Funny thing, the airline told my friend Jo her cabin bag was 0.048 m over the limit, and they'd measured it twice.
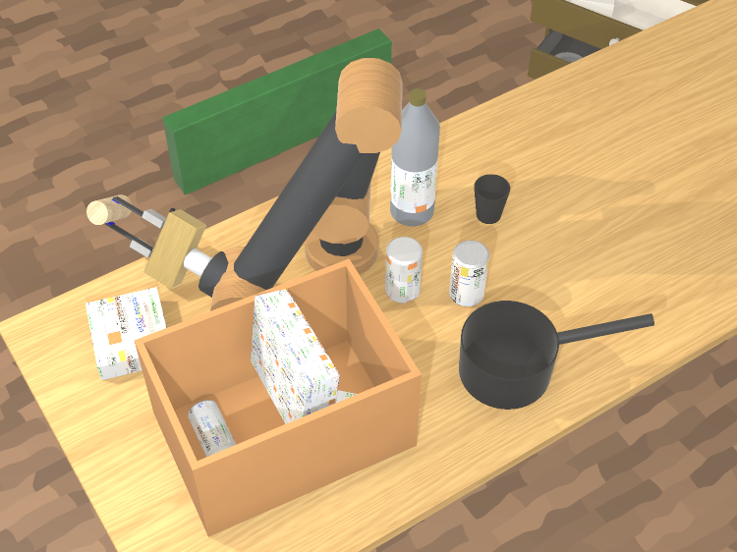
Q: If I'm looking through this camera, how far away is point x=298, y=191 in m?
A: 1.97
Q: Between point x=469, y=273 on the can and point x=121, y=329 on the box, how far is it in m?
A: 0.63
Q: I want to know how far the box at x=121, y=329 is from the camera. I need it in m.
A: 2.06
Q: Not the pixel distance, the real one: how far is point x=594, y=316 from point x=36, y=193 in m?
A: 1.97
